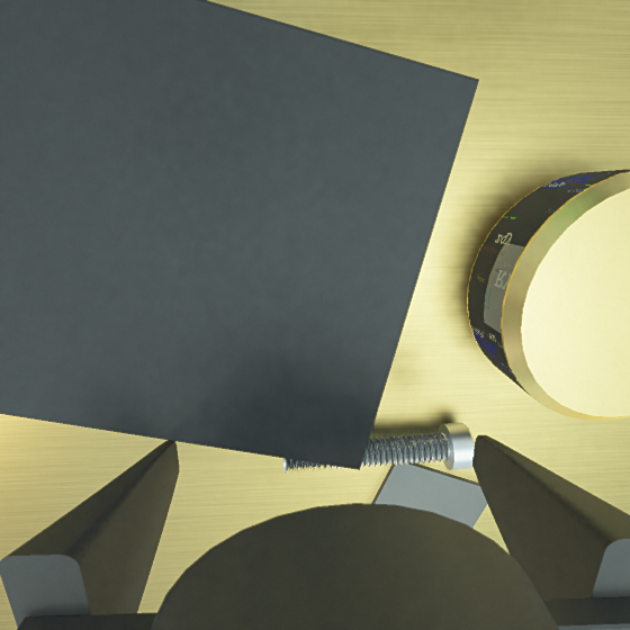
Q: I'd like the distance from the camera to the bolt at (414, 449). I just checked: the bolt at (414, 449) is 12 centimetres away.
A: 12 centimetres, going by the figure you gave.
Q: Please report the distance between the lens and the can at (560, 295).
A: It's 9 centimetres away.
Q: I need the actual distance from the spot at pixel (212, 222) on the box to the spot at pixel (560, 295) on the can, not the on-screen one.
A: It comes to 7.9 centimetres.
